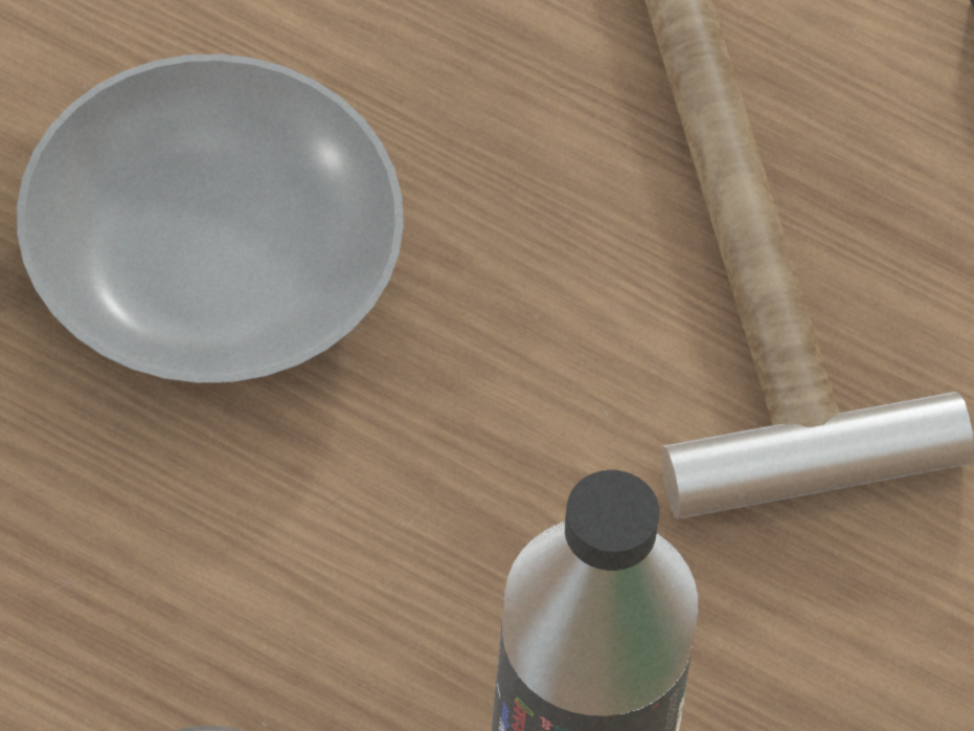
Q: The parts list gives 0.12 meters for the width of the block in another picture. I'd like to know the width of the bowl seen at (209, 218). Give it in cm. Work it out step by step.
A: Depth ≈ 201.7 cm
Edges: (17, 218), (402, 218)
Apparent size = 402 − 17 = 385 px
Focal length ≈ 5470 px
True size = depth × apparent size ÷ focal length = 201.7 × 385 ÷ 5470 = 14.2 cm
